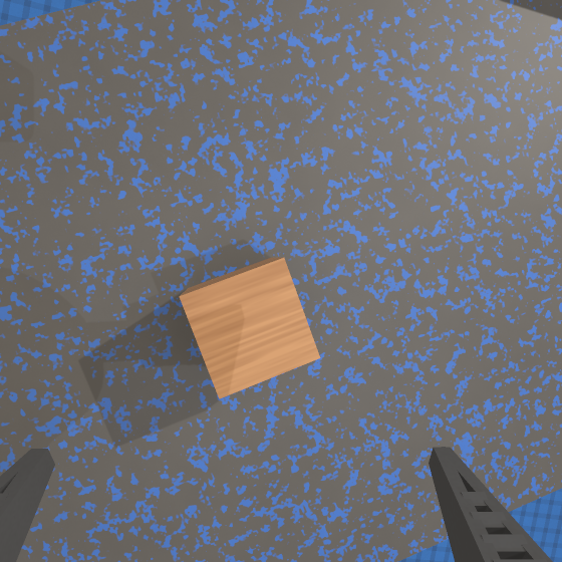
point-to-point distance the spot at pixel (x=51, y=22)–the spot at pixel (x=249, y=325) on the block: 205 mm.
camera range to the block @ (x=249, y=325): 208 mm.
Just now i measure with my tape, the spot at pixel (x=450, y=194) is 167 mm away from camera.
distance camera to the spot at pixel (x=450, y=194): 167 mm.
